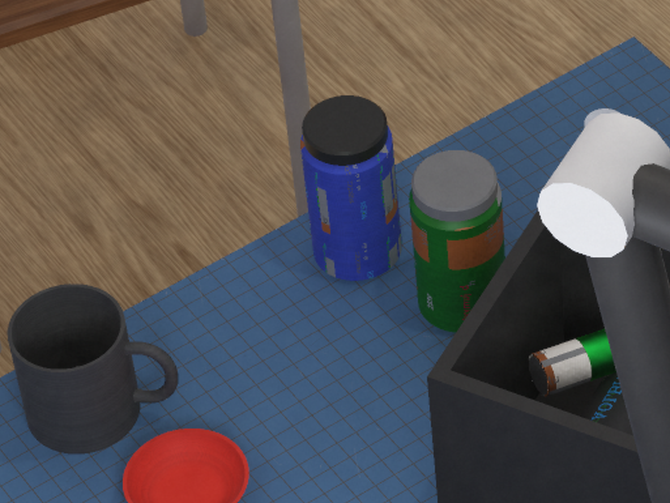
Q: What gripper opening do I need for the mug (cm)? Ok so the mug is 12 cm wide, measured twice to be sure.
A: According to the information above, 12 cm.
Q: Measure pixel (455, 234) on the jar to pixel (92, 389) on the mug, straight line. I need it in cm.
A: 28 cm
